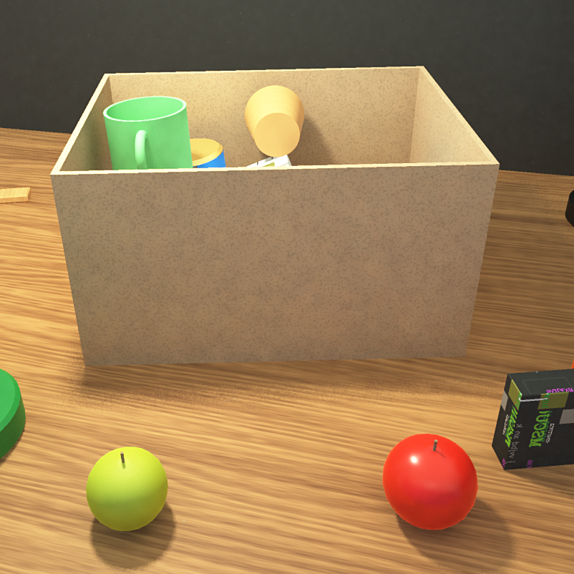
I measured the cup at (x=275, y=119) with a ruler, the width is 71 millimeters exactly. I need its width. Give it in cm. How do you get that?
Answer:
True size = 7.1 cm (as stated)
There's nothing to calculate: the width is 7.1 cm.
